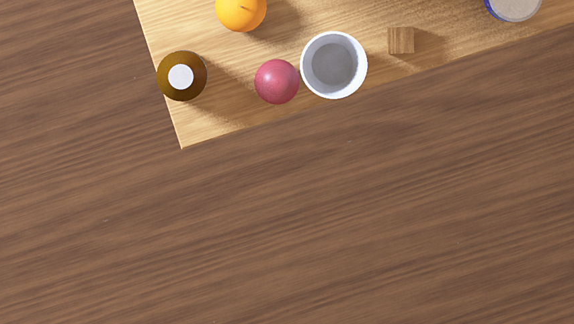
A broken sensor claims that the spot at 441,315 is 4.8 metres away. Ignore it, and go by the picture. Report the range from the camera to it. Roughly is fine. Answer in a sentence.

The camera is 5.6 metres from the spot at 441,315.

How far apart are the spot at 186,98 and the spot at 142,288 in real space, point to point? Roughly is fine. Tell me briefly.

1 metre or so.

